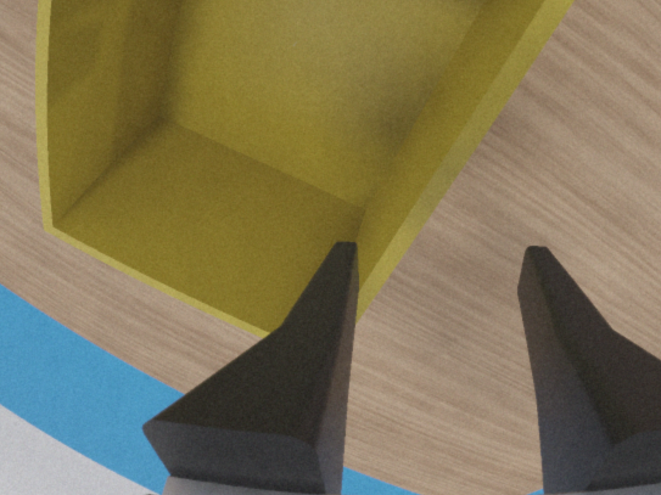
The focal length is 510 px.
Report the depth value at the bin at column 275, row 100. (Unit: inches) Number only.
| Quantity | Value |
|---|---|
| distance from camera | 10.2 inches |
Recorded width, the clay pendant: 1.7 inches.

10.2

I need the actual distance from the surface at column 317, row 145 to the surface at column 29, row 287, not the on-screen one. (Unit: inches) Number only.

15.1

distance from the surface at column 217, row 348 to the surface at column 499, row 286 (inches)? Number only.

10

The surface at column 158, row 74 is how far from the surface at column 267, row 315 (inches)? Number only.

5.5

